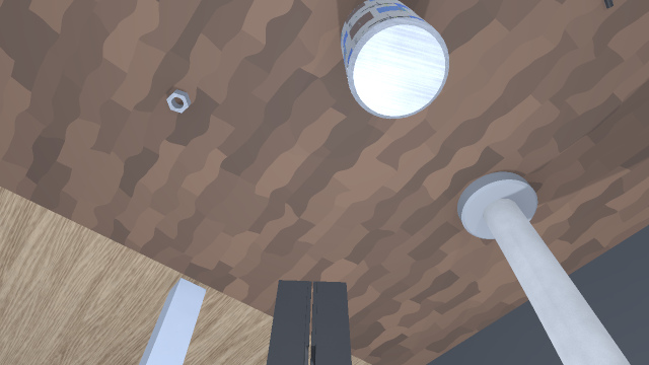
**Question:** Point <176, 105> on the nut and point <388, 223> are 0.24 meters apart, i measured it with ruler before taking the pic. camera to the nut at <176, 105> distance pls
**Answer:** It's 0.33 meters away.

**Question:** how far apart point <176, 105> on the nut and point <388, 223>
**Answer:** Straight line: 0.24 meters.

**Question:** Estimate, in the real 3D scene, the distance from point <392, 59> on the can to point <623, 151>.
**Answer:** I get 0.29 meters.

